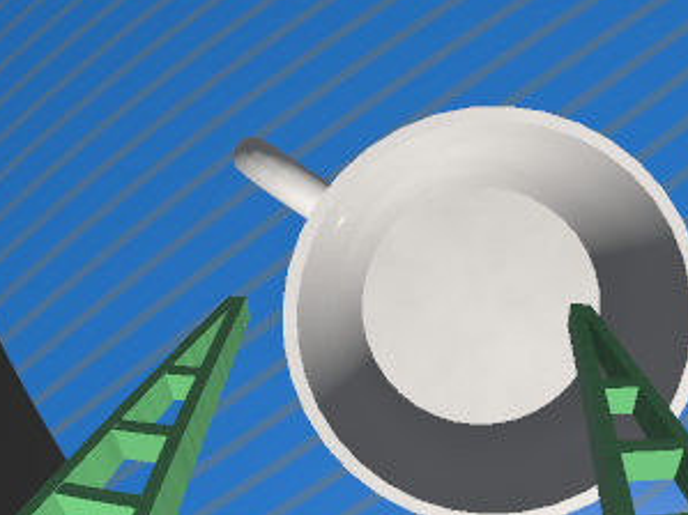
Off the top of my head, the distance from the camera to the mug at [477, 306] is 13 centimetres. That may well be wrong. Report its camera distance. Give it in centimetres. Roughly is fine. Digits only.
23
